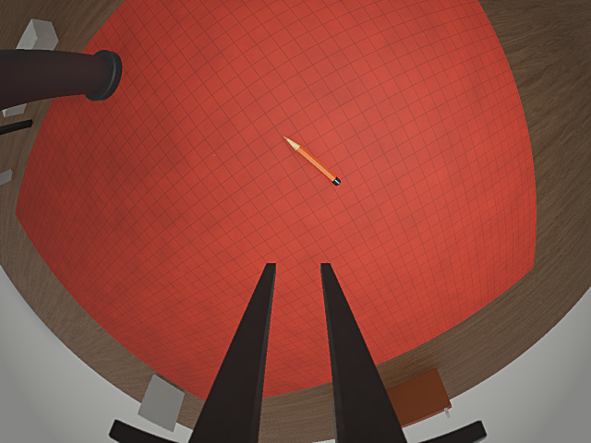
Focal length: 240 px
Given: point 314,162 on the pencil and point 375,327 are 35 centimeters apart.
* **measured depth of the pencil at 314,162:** 28.7 centimeters.
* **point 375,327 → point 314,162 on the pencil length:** 35 centimeters.
